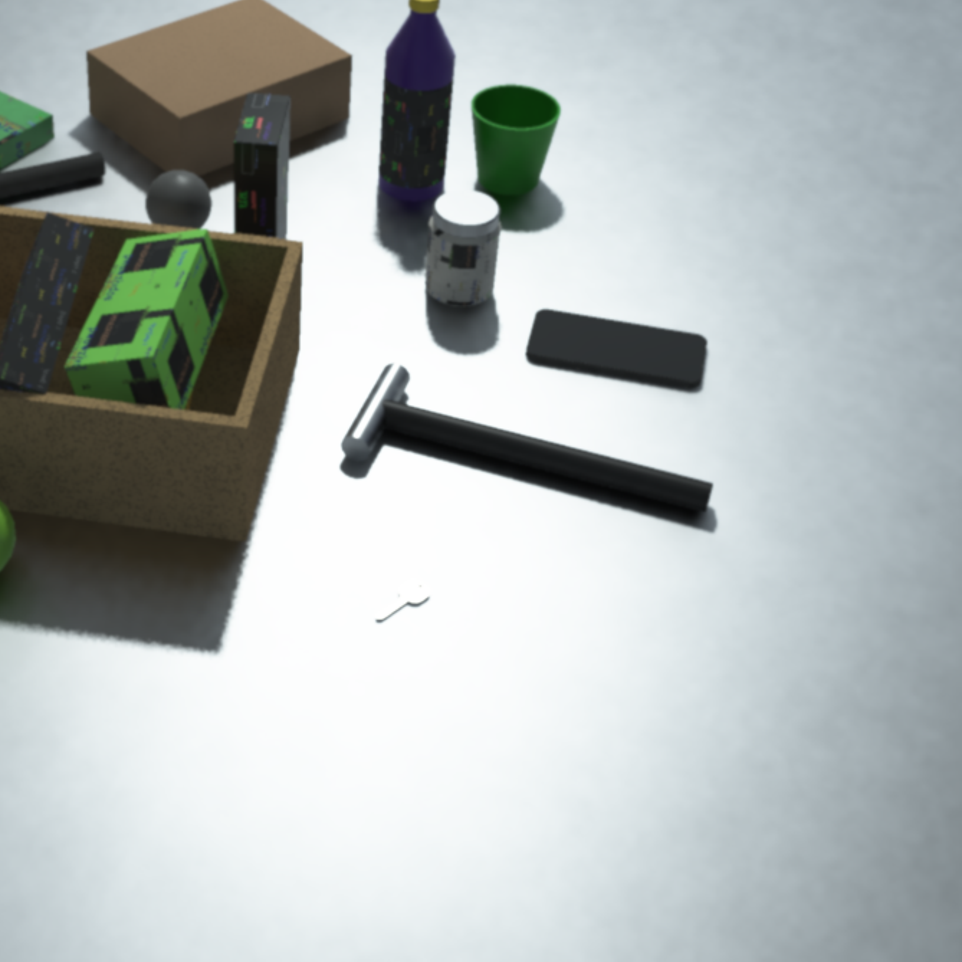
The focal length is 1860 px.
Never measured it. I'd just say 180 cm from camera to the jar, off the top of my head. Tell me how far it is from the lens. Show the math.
Actual size: about 6.5 cm
Opposite edges: (427, 245), (497, 251)
Size in pixels = sqrt((497 - 427)^2 + (251 - 245)^2) = 70 px
Distance from the camera = focal length * actual size / size in pixels = 1860 * 6.5 / 70 = 172.7 cm
